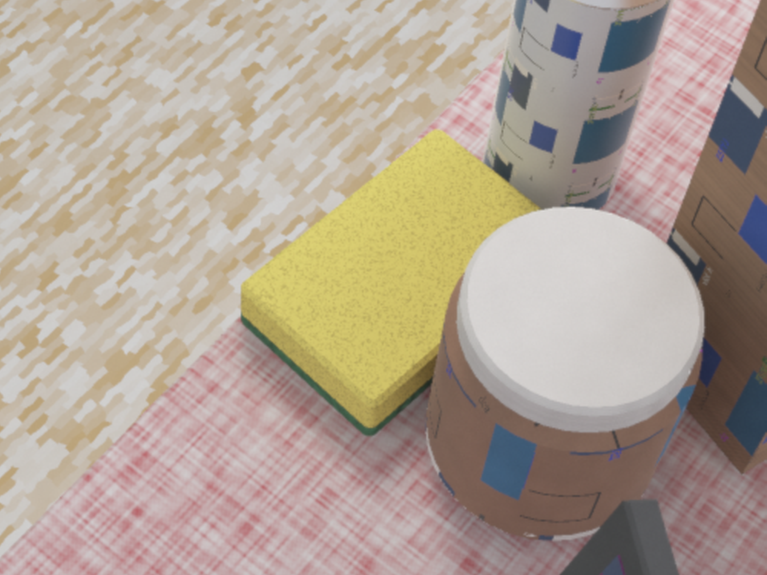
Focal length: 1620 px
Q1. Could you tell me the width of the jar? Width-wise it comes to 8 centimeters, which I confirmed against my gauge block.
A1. 8 centimeters

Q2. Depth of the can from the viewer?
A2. 54.4 centimeters

